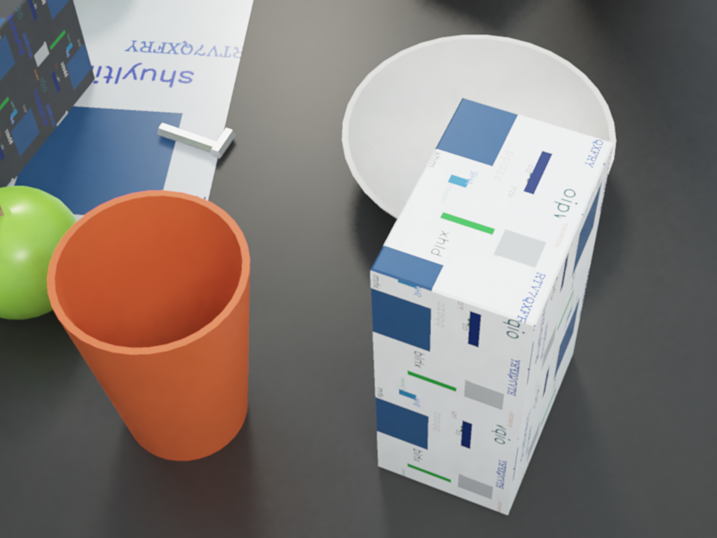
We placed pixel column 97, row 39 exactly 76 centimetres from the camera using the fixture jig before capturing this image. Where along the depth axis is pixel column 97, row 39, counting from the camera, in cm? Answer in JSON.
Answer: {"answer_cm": 76}
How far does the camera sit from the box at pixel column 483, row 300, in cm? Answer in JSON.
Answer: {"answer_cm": 45.7}
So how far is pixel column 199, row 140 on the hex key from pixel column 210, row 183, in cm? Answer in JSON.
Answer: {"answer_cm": 2.6}
